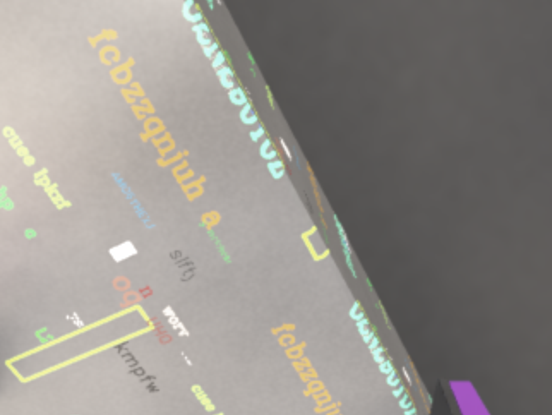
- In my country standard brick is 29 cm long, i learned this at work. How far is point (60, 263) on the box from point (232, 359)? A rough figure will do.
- 3 cm
